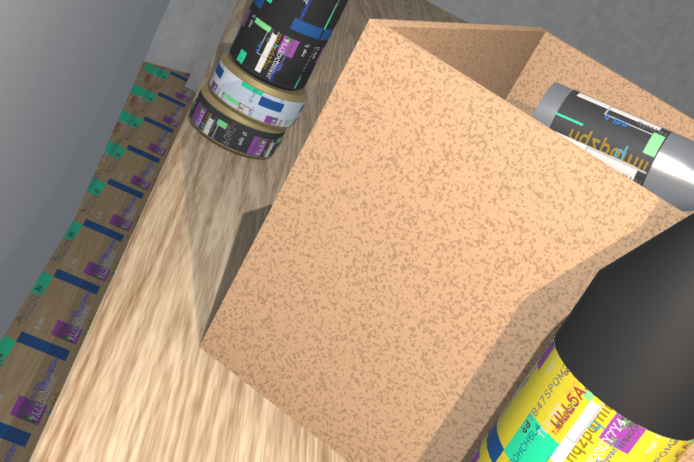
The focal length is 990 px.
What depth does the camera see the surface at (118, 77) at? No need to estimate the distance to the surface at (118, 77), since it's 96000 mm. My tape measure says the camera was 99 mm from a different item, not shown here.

I think there's been a mix-up: it looks like 1827 mm, not 96000 mm.

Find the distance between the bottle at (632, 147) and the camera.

700 mm

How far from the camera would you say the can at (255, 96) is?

857 mm

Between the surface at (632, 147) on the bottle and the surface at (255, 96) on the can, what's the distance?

327 mm

